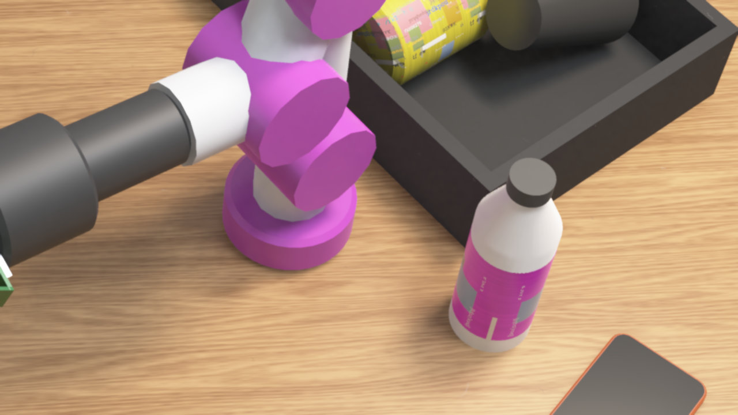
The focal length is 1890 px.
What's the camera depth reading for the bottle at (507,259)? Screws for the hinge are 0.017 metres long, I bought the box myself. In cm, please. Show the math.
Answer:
Real span ≈ 5.7 cm
Edges: (467, 240), (550, 268)
Span in pixels = sqrt((550 - 467)^2 + (268 - 240)^2) = 88 px
Distance = focal length * real span / span in pixels = 1890 * 5.7 / 88 = 122.4 cm
